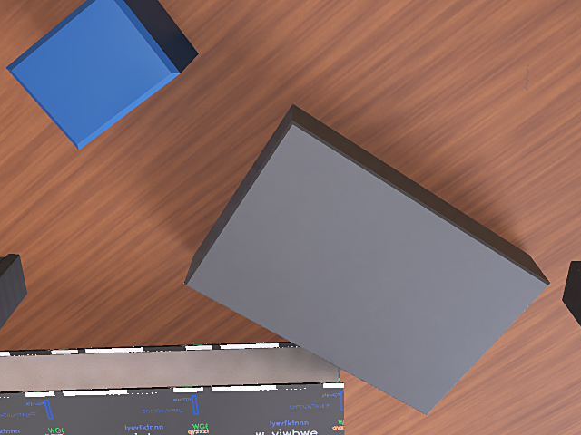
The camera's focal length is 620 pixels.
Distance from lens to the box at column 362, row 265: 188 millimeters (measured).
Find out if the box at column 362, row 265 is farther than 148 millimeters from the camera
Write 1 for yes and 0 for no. 1
